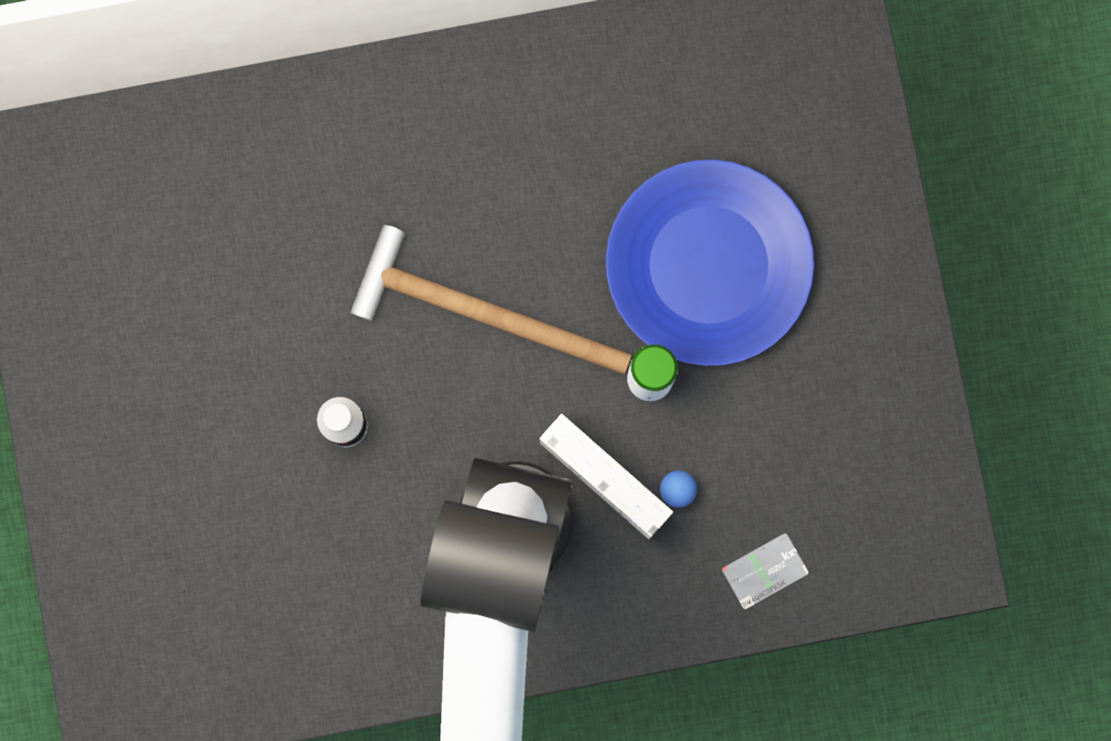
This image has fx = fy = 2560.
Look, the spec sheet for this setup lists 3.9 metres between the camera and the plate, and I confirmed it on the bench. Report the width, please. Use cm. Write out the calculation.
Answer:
Distance from the camera ≈ 390.0 cm (given)
Opposite edges: (619, 212), (800, 311)
Size in pixels = sqrt((800 - 619)^2 + (311 - 212)^2) = 206 px
Real size = distance from the camera * size in pixels / focal length = 390.0 * 206 / 2560 = 31.4 cm
